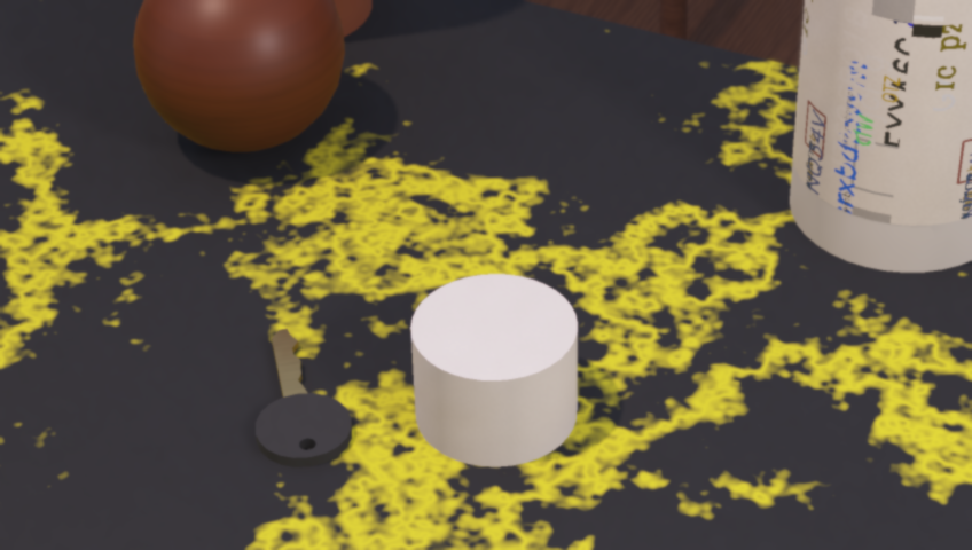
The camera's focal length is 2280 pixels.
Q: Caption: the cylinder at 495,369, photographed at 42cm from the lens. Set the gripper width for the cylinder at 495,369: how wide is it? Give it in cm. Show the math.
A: Depth = 42.0 cm (from the question)
Endpoints: (414, 370), (577, 370)
Span in the image = 577 - 414 = 163 px
True span = depth · span in the image / focal length = 42.0 · 163 / 2280 = 3.0 cm
